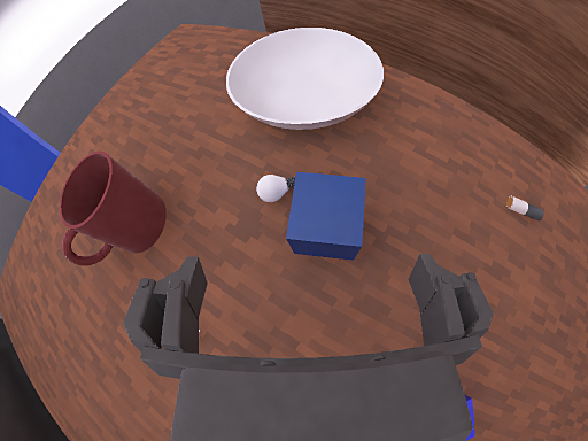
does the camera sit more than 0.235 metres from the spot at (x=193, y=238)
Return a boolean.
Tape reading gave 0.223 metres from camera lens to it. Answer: False
